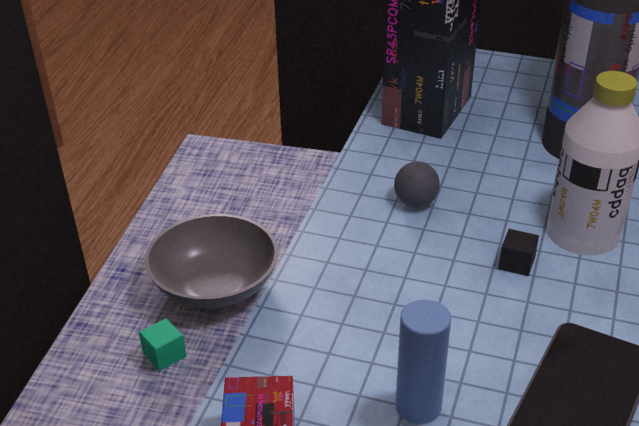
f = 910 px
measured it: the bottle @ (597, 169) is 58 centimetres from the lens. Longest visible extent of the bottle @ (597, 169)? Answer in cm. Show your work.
Distance = 58.0 cm (your figure)
Opposite edges: (575, 252), (620, 72)
Size in pixels = sqrt((620 - 575)^2 + (252 - 72)^2) = 186 px
Physical size = distance * size in pixels / focal length = 58.0 * 186 / 910 = 11.9 cm
